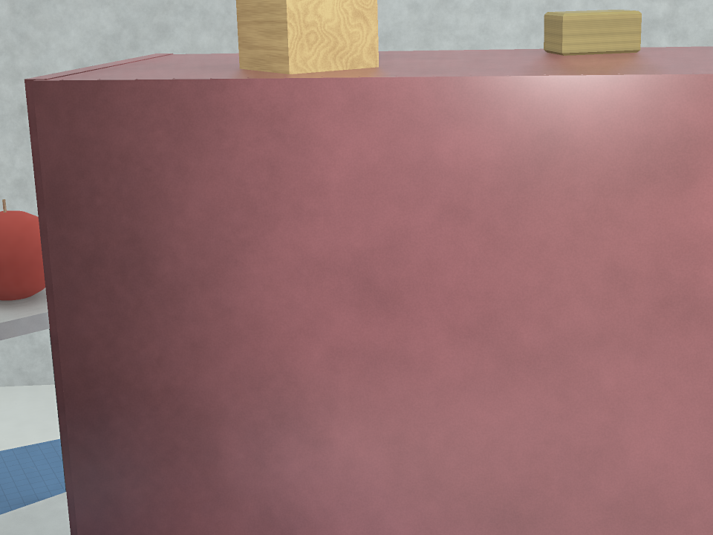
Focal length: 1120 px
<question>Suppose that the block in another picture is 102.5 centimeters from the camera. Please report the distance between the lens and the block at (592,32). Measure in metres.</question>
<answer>0.621</answer>
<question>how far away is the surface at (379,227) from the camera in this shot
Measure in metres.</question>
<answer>0.544</answer>
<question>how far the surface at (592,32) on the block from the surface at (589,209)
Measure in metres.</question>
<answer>0.145</answer>
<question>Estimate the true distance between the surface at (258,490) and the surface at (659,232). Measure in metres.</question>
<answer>0.246</answer>
